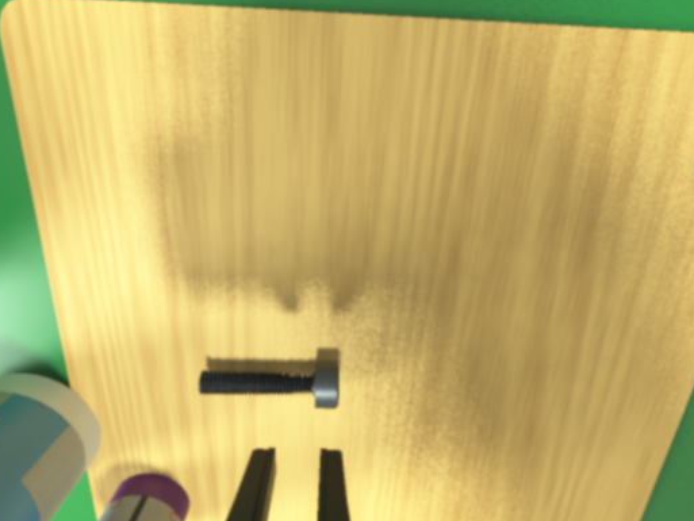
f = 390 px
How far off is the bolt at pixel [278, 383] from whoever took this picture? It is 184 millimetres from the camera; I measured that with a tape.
The camera is 184 millimetres from the bolt at pixel [278, 383].
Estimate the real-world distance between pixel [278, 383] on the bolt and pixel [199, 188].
It comes to 97 millimetres.
